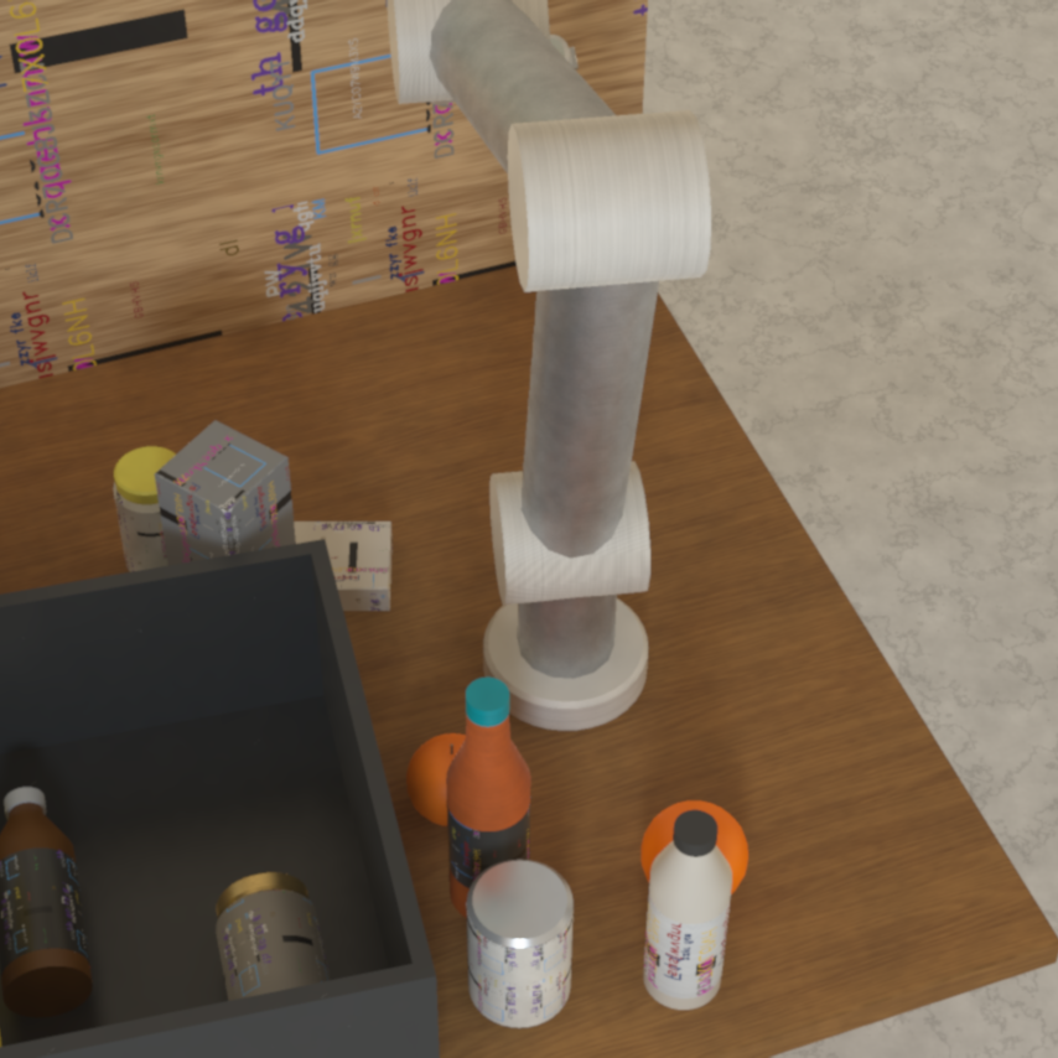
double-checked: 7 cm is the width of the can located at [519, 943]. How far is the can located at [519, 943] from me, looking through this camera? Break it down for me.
Real span: about 7.0 cm, as given
Edge pixels: (467, 944), (571, 944)
Apparent span = 571 - 467 = 104 px
Focal length: about 2400 px
Distance = focal length * real span / apparent span = 2400 * 7.0 / 104 = 161.5 cm
